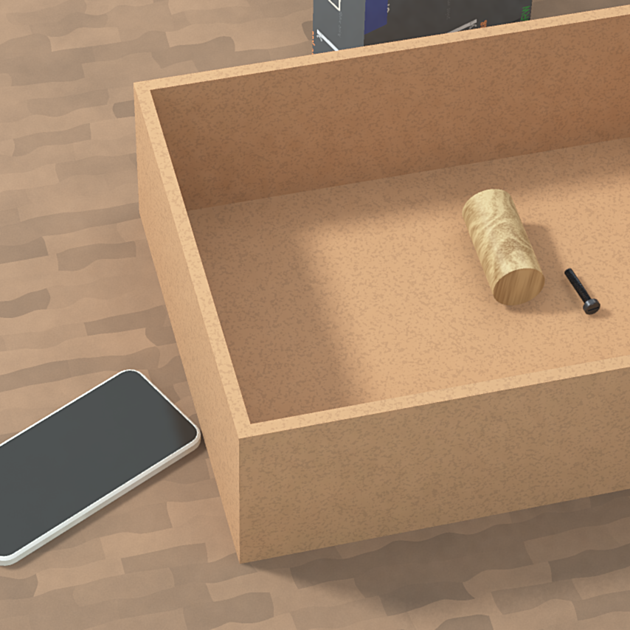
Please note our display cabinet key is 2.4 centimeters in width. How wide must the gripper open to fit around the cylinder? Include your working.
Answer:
Depth ≈ 180.4 cm
Endpoints: (478, 257), (528, 237)
Size in the image = √((528 − 478)² + (257 − 237)²) = 54 px
Focal length ≈ 2770 px
Actual size = depth × size in the image / focal length = 180.4 × 54 / 2770 = 3.5 cm
